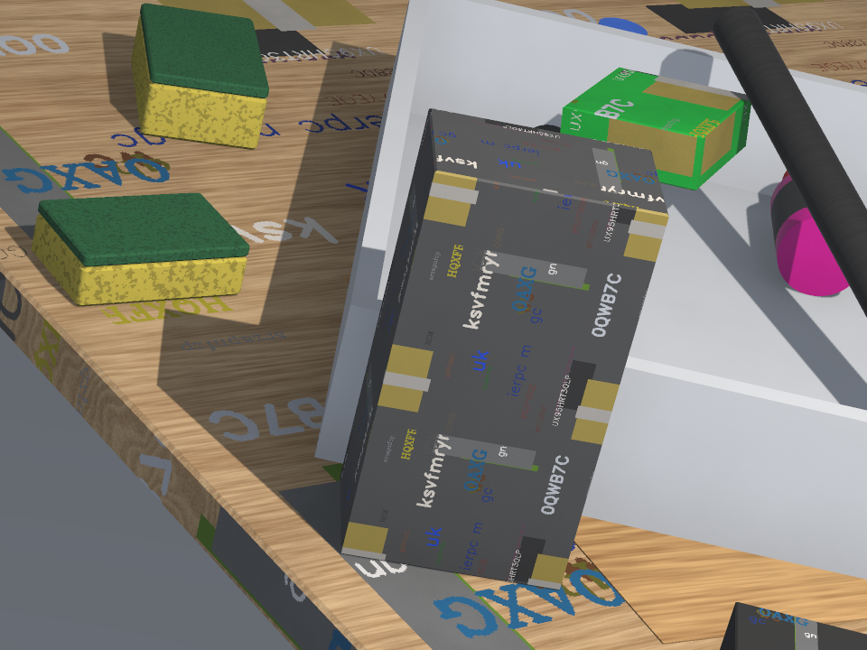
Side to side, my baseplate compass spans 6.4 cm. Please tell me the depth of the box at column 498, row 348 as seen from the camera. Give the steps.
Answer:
Physical span ≈ 10.4 cm
Endpoints: (377, 323), (620, 382)
Span in pixels = √((620 − 377)² + (382 − 323)²) = 250 px
Focal length ≈ 2650 px
Depth = focal length × physical span / span in pixels = 2650 × 10.4 / 250 = 110.2 cm
